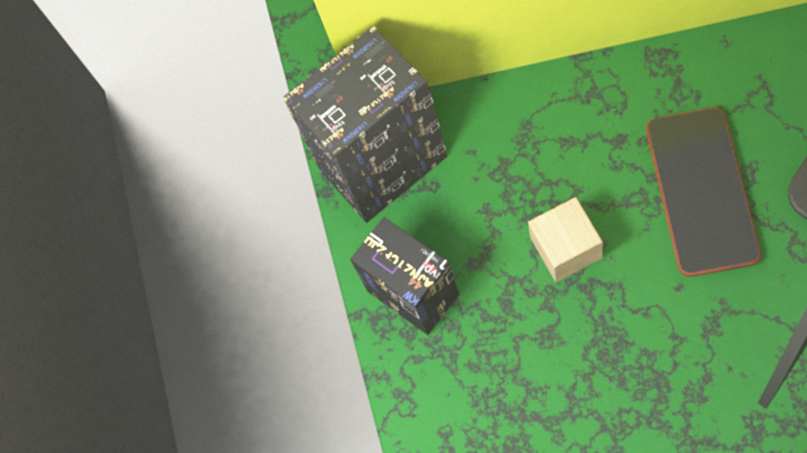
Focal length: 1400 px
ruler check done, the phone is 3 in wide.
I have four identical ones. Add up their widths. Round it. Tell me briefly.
That would be 12 in.

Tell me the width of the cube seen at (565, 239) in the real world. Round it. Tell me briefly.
2 in

